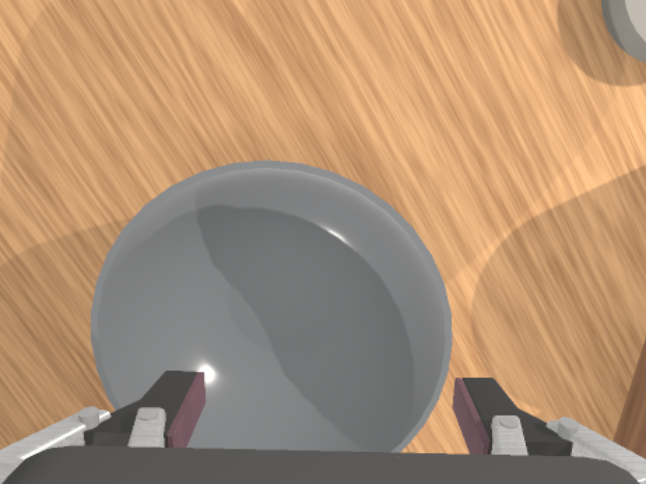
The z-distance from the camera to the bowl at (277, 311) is 26.2 centimetres.
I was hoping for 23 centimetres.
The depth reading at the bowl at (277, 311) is 26.2 centimetres.
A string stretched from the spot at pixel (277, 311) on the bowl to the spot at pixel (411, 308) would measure 7.2 centimetres.
